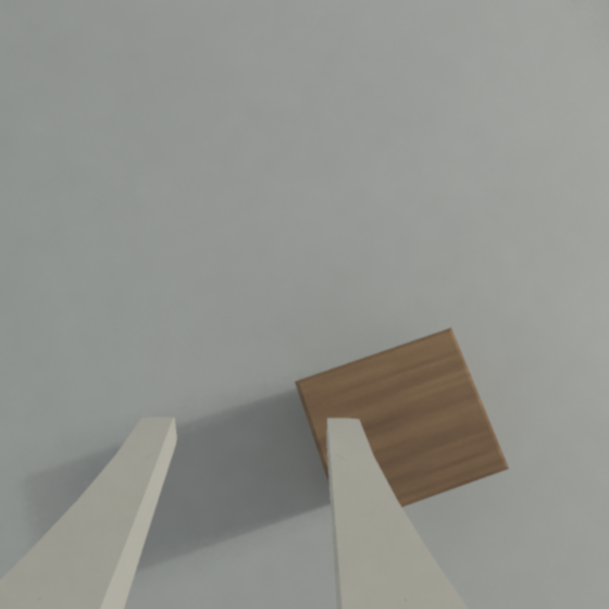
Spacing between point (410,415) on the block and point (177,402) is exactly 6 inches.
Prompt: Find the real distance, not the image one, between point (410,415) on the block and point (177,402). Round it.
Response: No need to estimate: it's 6 inches.

